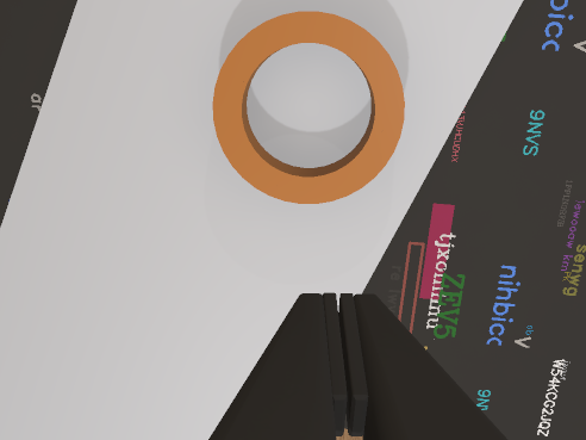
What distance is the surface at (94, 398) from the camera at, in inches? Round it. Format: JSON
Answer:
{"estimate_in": 16}
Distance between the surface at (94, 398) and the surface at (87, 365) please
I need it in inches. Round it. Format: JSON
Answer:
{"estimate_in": 1}
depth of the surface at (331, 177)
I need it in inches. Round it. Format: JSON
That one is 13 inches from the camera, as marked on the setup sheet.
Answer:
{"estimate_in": 13}
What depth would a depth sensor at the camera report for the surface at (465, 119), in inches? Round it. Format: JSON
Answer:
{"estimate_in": 13}
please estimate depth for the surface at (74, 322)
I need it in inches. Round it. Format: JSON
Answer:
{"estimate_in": 16}
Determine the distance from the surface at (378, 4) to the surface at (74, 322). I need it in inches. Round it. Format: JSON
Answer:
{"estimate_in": 11}
